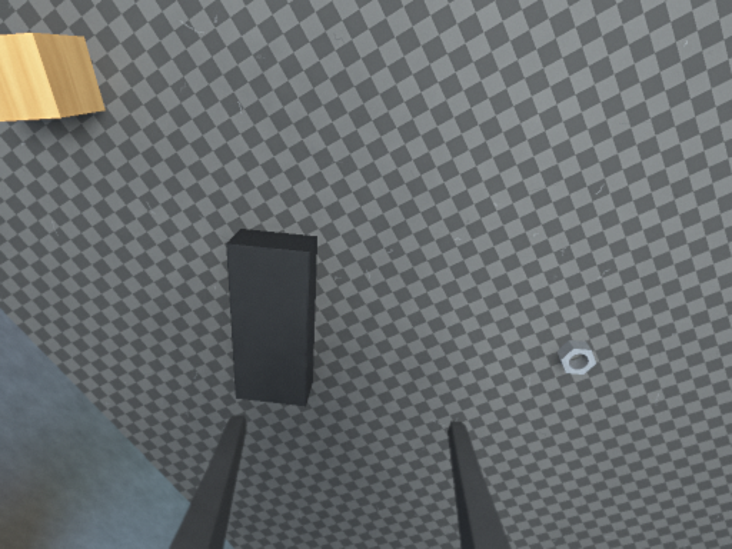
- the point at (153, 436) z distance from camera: 11.9 inches
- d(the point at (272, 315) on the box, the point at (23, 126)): 5.9 inches
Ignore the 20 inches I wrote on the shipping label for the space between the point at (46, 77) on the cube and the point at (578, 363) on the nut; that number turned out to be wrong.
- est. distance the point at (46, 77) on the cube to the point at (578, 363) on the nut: 11.1 inches
